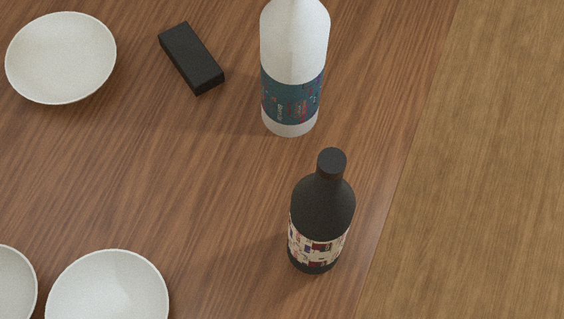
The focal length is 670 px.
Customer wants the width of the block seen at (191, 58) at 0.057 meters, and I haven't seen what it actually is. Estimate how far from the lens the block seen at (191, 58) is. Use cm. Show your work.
True size ≈ 5.7 cm
Endpoints: (176, 68), (205, 48)
Size in pixels = √((205 − 176)² + (68 − 48)²) = 35 px
Depth = focal length × true size ÷ size in pixels = 670 × 5.7 ÷ 35 = 109.1 cm
